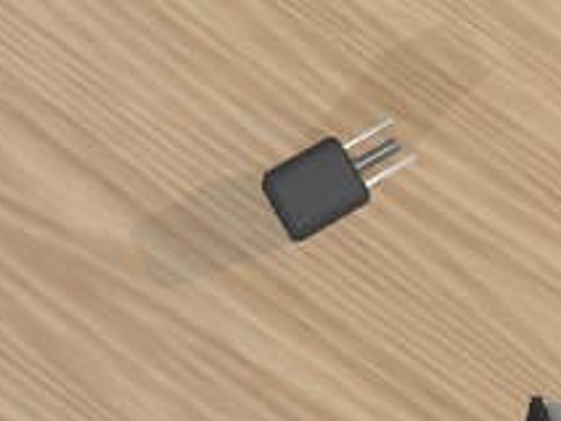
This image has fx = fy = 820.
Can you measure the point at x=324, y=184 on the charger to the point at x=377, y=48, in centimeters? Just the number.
6.4
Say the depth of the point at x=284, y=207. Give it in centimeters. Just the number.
23.2
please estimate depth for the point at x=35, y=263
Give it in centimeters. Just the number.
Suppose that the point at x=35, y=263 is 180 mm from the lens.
18
